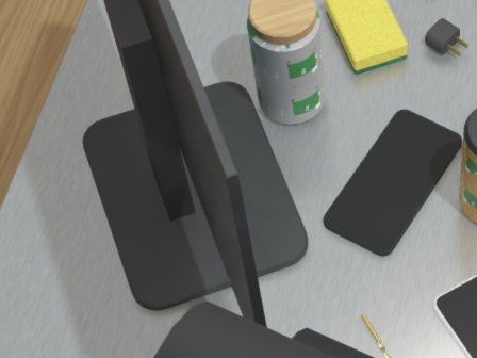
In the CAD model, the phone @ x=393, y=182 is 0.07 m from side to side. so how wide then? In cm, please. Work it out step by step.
Real size = 7.0 cm, as given
No estimate is needed, so the answer is 7.0 cm.
